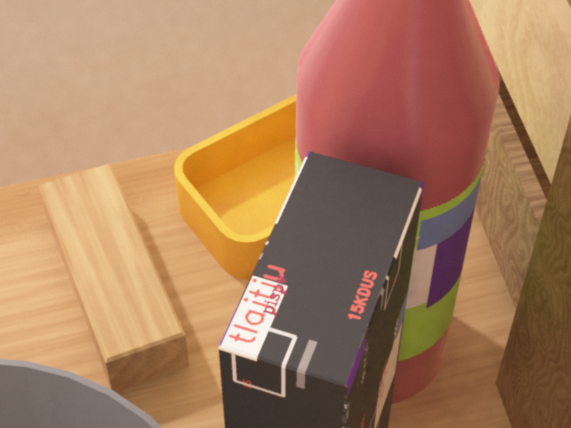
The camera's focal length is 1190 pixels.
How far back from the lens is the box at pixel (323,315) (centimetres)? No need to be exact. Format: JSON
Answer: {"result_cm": 38}
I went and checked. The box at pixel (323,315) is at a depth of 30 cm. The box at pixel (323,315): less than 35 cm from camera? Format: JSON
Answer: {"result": true}
